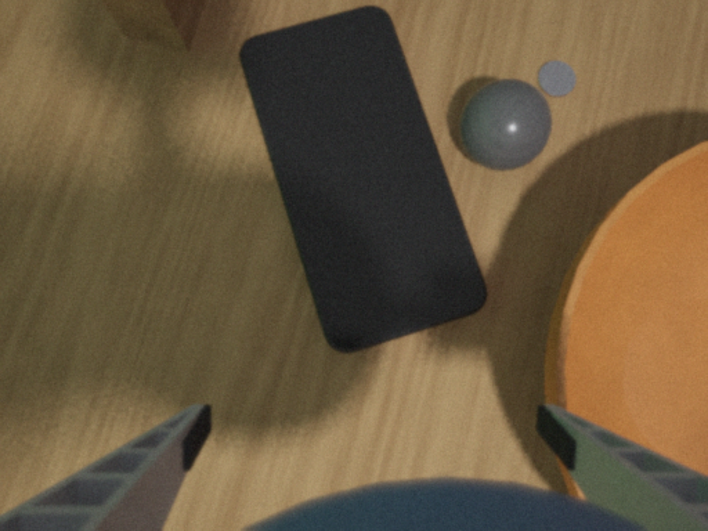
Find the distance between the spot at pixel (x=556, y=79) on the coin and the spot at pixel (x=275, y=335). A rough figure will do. 18 centimeters.
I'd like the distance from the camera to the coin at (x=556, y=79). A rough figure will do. 26 centimeters.
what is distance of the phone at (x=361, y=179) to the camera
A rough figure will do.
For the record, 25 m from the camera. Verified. About 25 centimeters, going by the photo. Is 25 m a typo?
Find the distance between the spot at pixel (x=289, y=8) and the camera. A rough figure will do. 27 centimeters.
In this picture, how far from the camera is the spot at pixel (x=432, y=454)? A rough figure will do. 24 centimeters.
